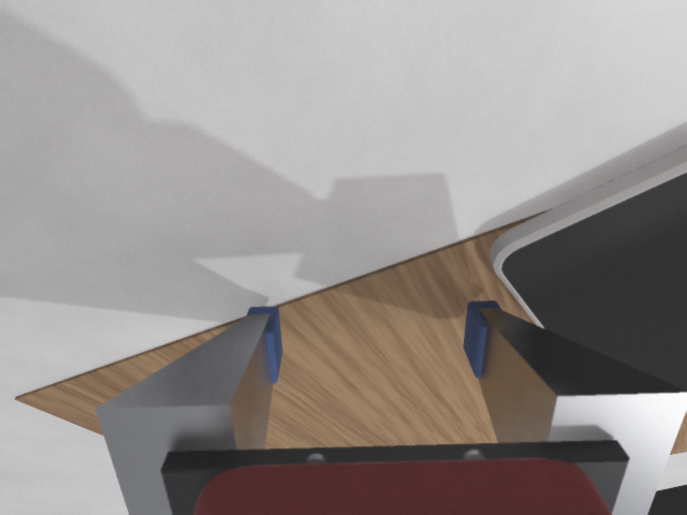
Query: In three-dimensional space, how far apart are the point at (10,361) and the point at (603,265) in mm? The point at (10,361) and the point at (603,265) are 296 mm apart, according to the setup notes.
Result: 296 mm
